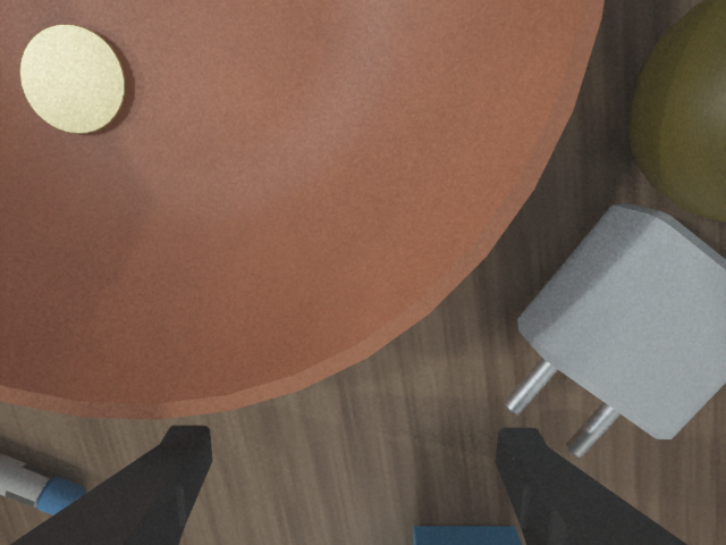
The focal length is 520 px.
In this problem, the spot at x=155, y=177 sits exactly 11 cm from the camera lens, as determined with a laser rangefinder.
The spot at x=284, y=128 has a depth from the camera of 10.8 cm.
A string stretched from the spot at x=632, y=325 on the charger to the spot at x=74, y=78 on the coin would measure 11.9 cm.
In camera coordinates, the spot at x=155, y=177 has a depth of 11 cm.
